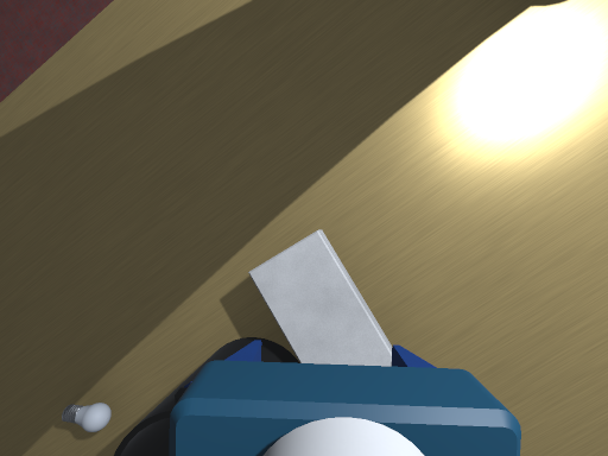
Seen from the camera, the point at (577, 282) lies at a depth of 20.5 centimeters.
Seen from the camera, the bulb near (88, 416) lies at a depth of 23.5 centimeters.
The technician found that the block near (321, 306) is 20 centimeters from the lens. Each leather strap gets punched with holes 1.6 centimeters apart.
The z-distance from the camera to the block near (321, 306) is 20 centimeters.
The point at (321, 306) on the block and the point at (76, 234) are 21 centimeters apart.
